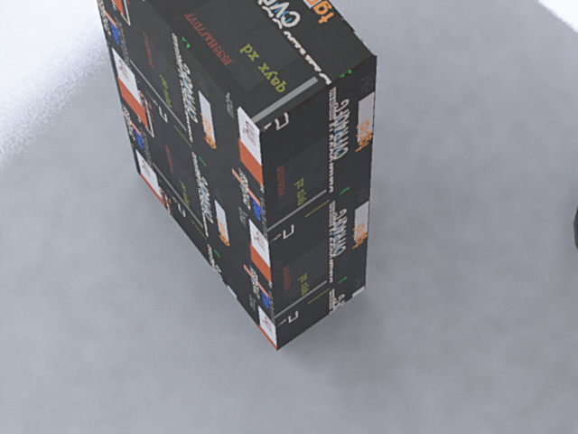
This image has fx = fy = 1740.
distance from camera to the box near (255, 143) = 45.1 centimeters
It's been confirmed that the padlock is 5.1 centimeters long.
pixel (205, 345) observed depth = 59.8 centimeters
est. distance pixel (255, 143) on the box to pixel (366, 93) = 3.6 centimeters
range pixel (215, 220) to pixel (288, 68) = 11.4 centimeters
